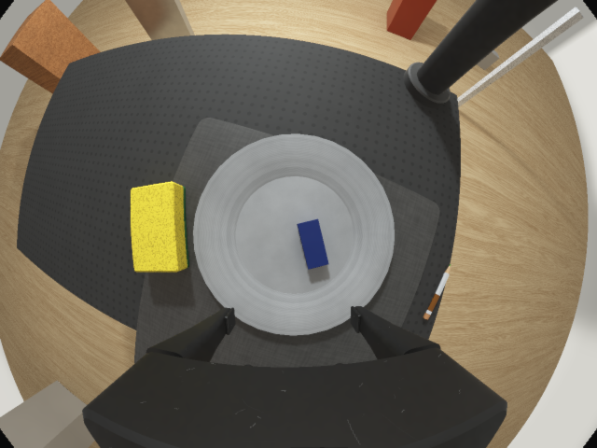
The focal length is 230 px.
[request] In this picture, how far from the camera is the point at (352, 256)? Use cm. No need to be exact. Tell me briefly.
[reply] About 28 centimetres from the camera.
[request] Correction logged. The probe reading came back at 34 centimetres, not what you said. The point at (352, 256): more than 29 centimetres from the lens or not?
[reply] Yes
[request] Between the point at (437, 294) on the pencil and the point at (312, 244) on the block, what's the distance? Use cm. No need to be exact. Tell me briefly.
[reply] Straight line: 26 centimetres.
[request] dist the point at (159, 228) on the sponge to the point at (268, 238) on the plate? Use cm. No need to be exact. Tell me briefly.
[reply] 17 centimetres
